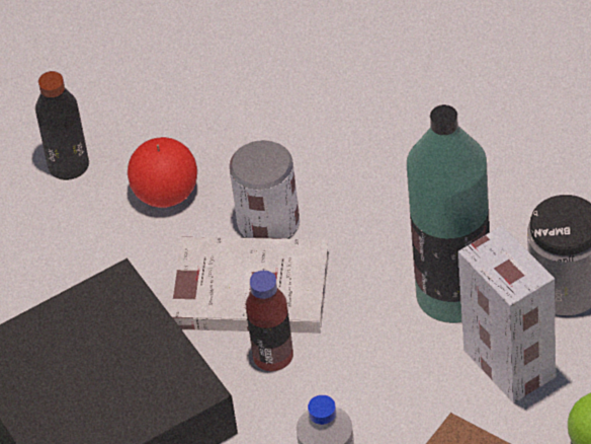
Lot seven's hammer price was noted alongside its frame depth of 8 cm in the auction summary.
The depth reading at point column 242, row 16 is 370 cm.
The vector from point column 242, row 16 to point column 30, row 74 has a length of 27 cm.
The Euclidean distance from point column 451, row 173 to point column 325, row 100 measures 45 cm.
